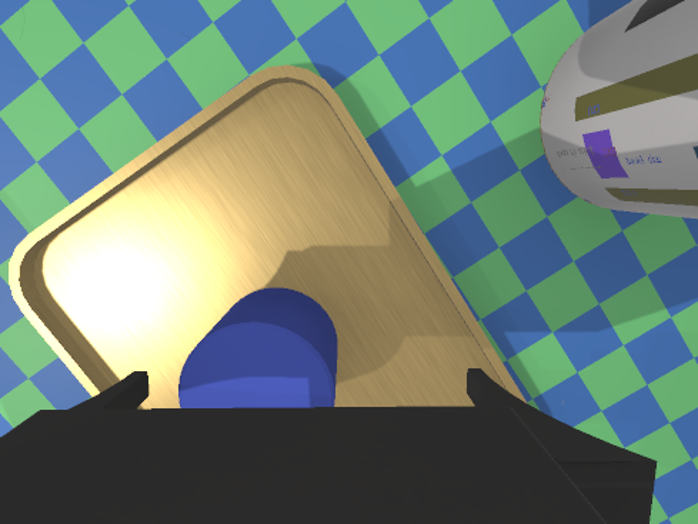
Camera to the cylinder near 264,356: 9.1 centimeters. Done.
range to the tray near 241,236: 11.8 centimeters
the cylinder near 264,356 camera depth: 9.1 centimeters
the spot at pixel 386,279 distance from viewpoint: 12 centimeters
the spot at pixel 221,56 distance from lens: 11 centimeters
